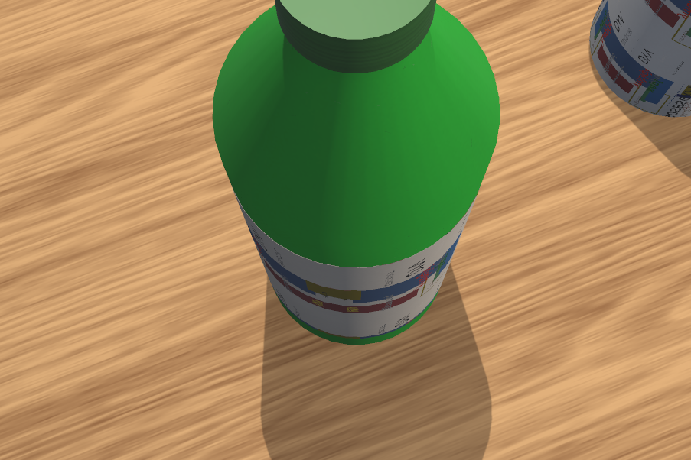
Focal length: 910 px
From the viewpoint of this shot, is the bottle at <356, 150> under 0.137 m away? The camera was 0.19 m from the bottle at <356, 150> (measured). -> nope
